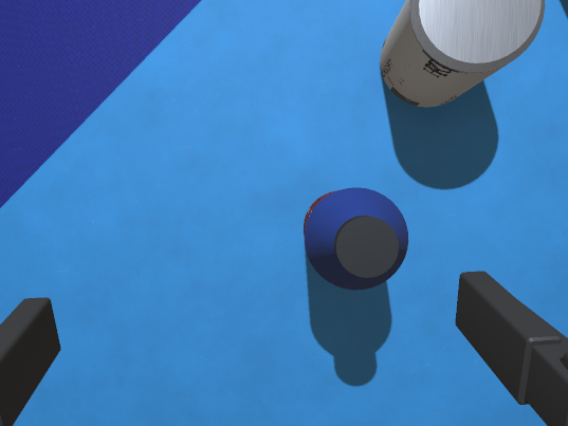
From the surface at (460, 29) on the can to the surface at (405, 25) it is 3.2cm.
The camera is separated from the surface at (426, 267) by 38.2cm.
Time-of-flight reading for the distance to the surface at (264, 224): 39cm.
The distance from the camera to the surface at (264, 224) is 39cm.
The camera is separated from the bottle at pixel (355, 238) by 23.2cm.
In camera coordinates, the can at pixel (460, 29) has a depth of 27.1cm.
